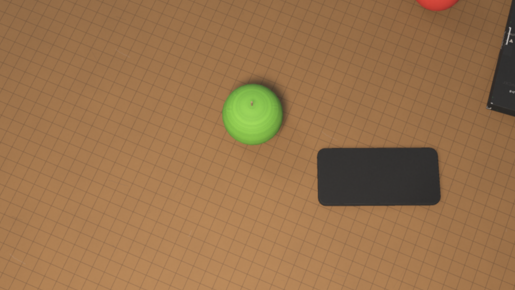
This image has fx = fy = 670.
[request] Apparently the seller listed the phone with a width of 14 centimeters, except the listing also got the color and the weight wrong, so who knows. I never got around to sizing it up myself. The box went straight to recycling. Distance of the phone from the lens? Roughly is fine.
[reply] 88 centimeters
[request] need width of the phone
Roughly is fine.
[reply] 8 centimeters
